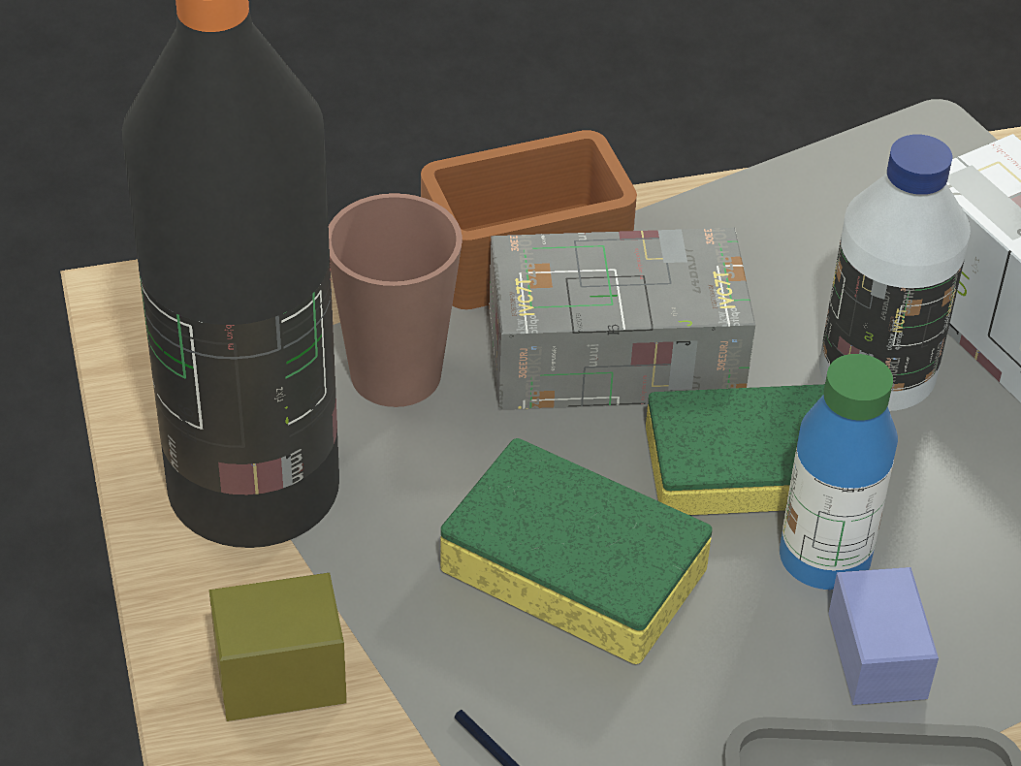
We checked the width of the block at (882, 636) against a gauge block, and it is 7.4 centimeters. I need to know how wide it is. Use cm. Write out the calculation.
True size: about 7.4 cm (your figure)
No estimate is needed, so the answer is 7.4 cm.
